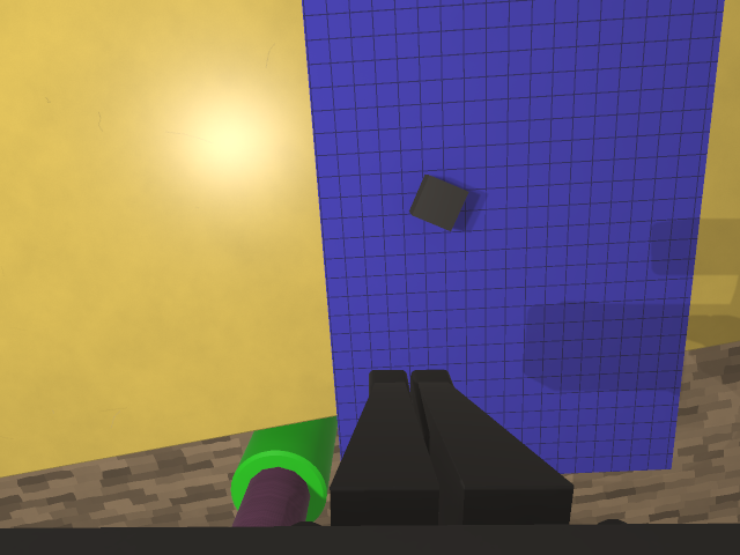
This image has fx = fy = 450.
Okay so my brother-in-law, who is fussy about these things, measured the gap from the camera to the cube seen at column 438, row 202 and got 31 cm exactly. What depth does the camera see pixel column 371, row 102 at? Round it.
The camera is 32 cm from pixel column 371, row 102.

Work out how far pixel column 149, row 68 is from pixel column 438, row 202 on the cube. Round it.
23 cm

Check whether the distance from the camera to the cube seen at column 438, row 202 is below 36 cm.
Yes.

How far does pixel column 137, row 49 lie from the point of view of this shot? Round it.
32 cm from the camera.

